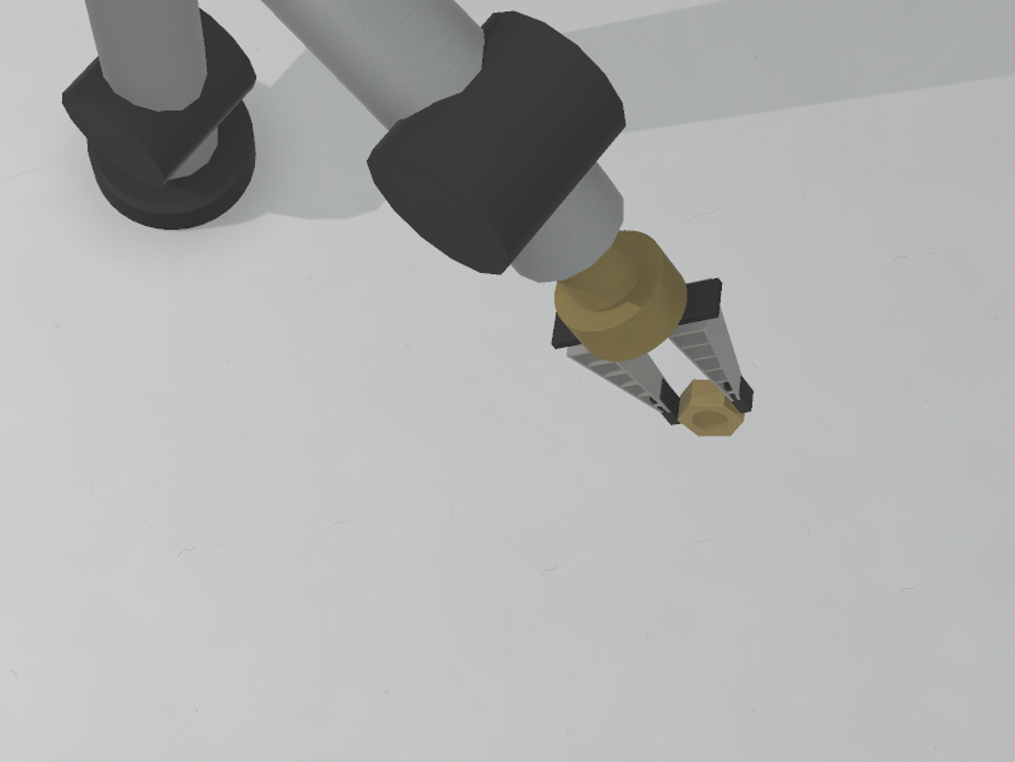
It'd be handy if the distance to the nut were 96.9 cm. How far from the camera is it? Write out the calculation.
Actual size: about 3.7 cm
Endpoints: (684, 391), (730, 435)
Apparent size = sqrt((730 - 684)^2 + (435 - 391)^2) = 64 px
Focal length: about 2120 px
Depth = focal length * actual size / apparent size = 2120 * 3.7 / 64 = 122.6 cm
